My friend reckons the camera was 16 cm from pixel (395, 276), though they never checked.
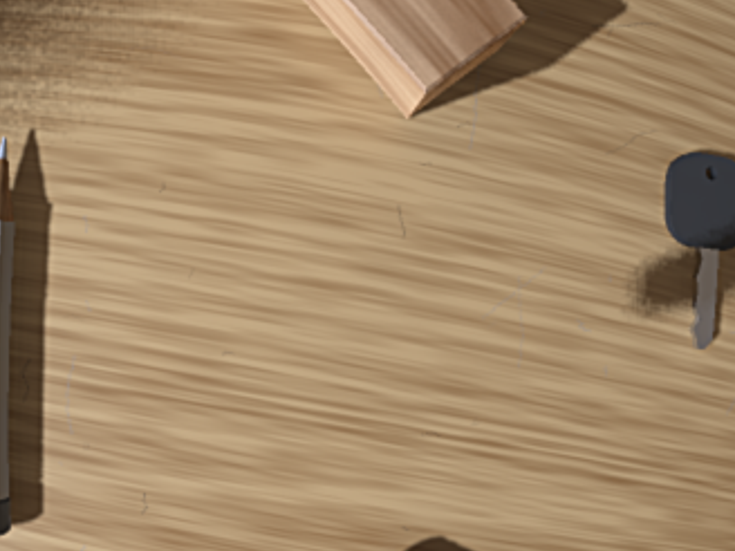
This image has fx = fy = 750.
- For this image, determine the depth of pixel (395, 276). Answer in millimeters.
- 196 millimeters
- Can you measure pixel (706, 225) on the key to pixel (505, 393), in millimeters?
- 76 millimeters
